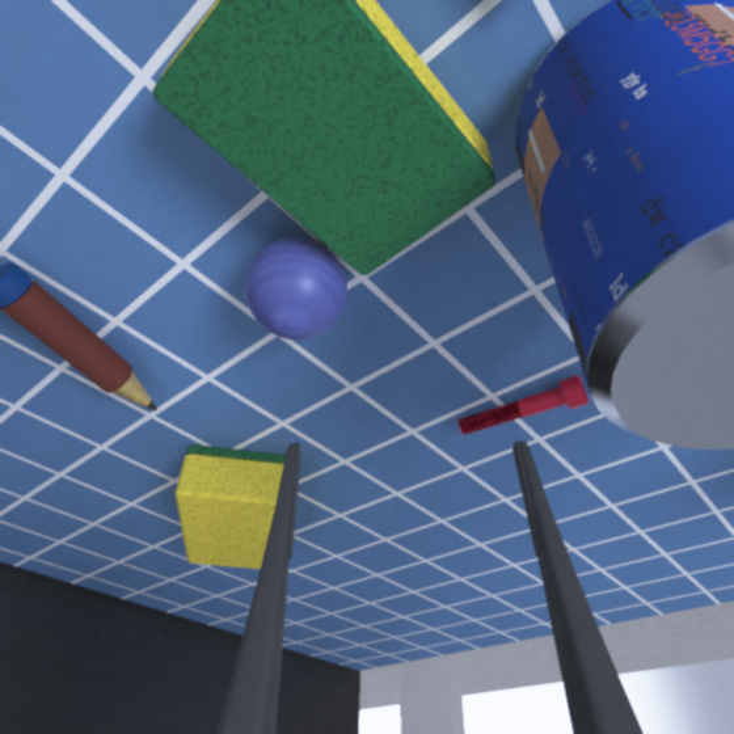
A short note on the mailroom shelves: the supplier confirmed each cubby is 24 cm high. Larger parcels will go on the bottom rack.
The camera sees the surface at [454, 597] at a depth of 53.7 cm.
